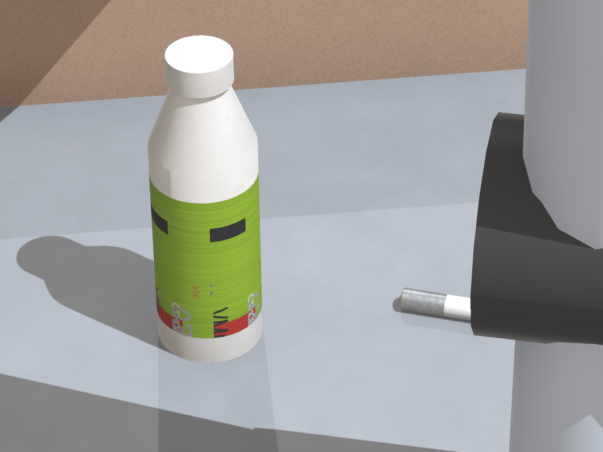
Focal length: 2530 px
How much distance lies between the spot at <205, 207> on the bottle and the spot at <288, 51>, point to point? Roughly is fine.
24 cm
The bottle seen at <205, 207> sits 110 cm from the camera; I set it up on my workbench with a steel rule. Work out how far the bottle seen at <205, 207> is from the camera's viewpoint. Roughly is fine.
110 cm
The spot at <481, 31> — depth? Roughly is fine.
132 cm
